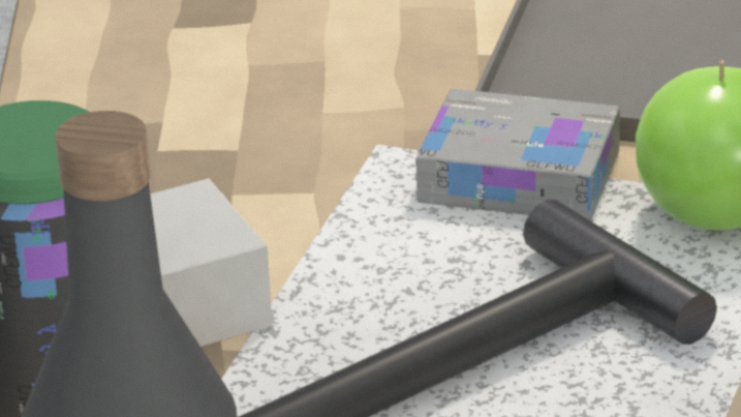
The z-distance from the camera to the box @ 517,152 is 1.6 m.
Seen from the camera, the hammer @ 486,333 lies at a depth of 1.4 m.
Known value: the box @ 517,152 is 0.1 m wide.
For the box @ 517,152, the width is 0.1 m.
